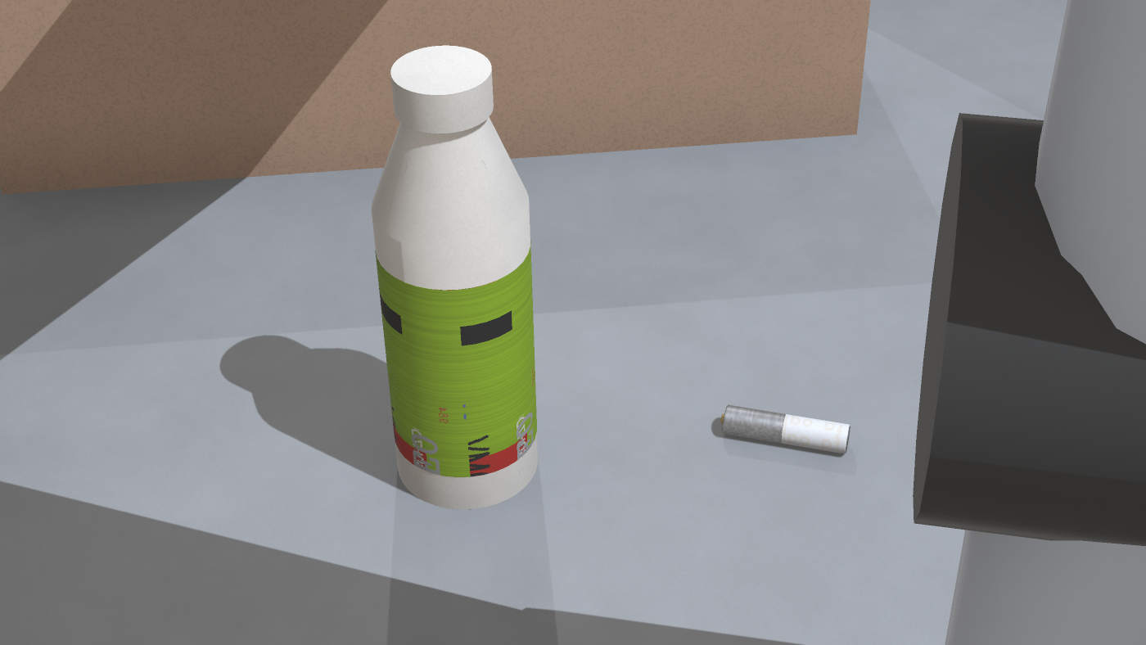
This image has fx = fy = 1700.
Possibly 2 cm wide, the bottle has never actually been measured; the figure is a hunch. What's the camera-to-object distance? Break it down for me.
Real size ≈ 4.8 cm
Opposite edges: (378, 280), (531, 274)
Size in pixels = √((531 − 378)² + (280 − 274)²) = 153 px
Depth = focal length × real size / size in pixels = 1700 × 4.8 / 153 = 53.3 cm
